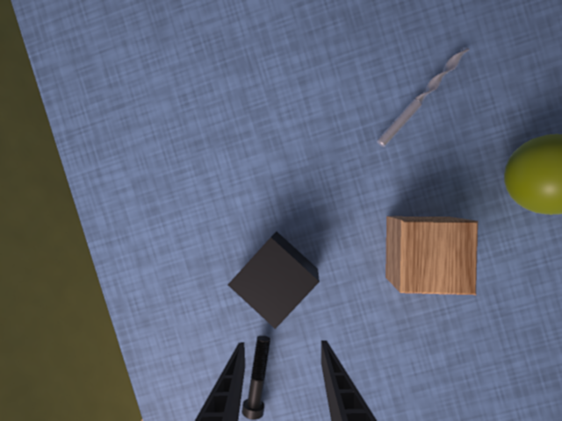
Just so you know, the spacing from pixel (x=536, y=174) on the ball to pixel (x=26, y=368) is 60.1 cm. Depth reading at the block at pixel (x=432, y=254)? 18.7 cm
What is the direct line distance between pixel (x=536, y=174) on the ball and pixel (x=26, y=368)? 60.1 cm
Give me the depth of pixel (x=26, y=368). 47.9 cm
